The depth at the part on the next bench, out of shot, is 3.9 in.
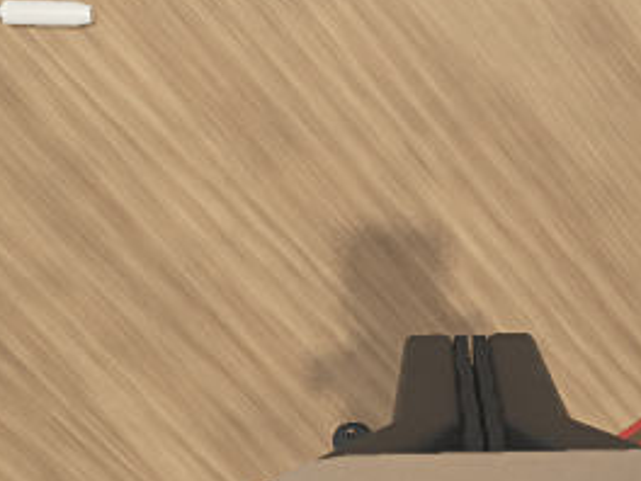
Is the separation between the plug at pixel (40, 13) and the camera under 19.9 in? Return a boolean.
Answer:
True
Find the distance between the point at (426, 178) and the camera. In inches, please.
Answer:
18 in
